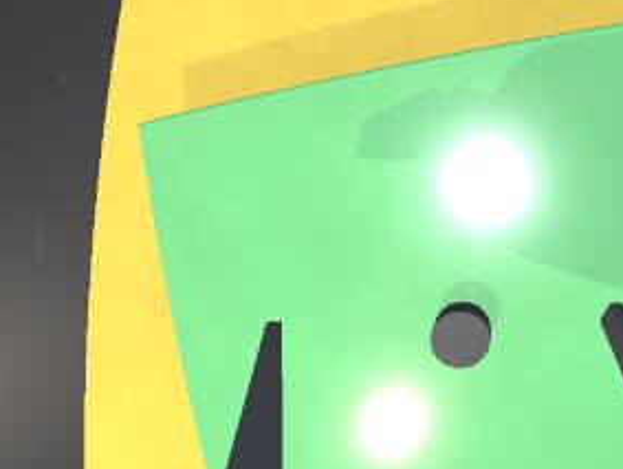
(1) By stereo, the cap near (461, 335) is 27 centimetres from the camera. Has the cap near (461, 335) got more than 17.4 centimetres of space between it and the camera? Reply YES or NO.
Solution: YES
